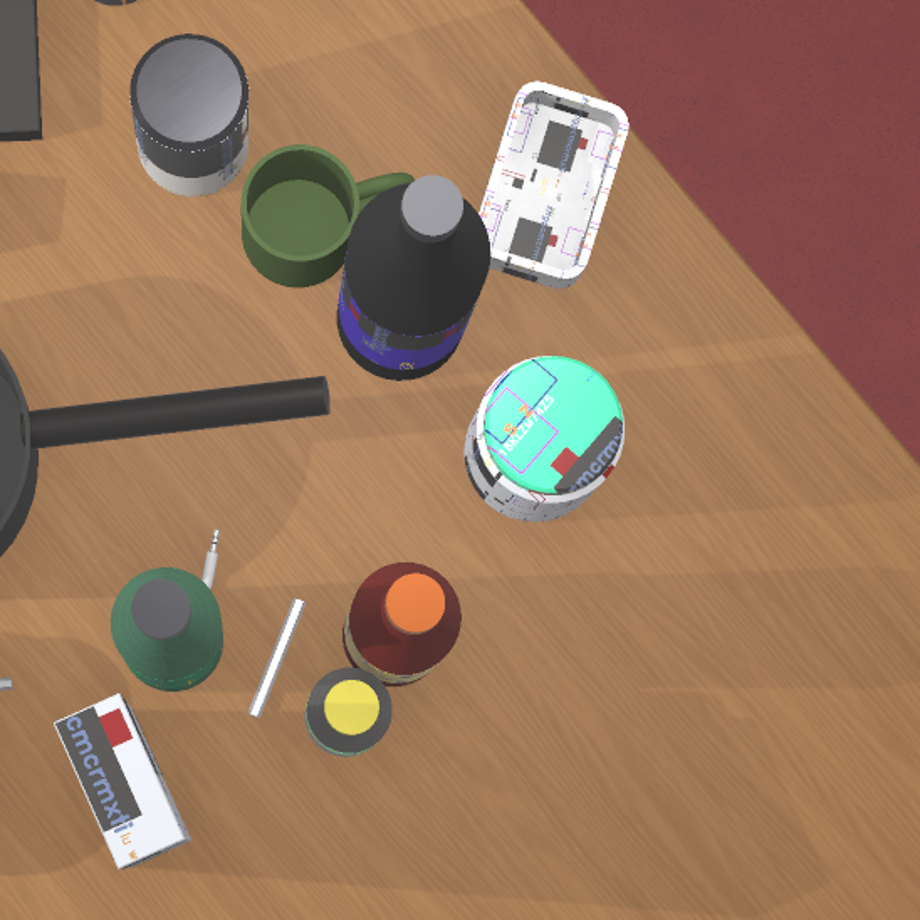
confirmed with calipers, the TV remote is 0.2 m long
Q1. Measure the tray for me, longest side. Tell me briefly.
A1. About 0.1 m, I think.

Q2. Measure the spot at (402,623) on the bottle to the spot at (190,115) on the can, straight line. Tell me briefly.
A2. 0.3 m or so.

